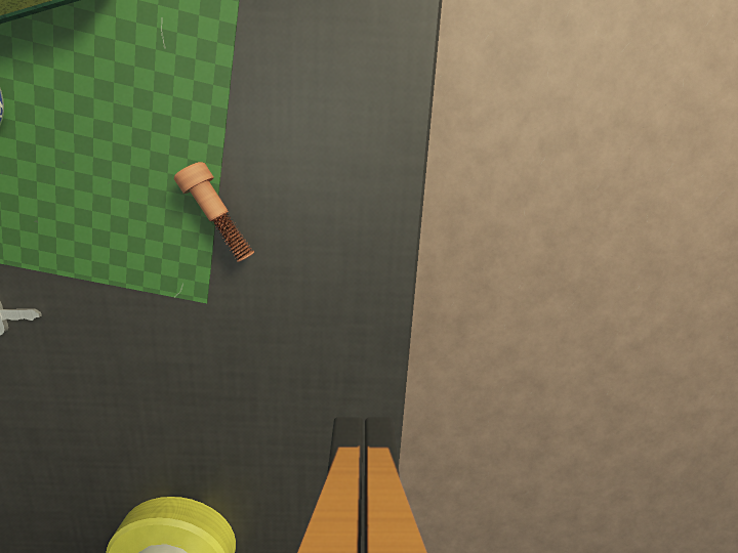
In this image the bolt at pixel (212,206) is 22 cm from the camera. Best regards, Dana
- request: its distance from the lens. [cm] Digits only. 22
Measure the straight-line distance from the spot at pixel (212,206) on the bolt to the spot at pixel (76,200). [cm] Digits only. 8.8
